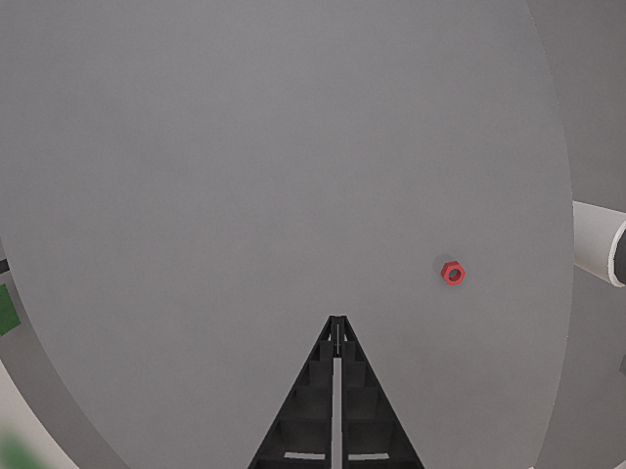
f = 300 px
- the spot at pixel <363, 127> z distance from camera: 23 centimetres
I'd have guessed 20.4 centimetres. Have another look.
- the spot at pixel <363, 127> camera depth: 23 centimetres
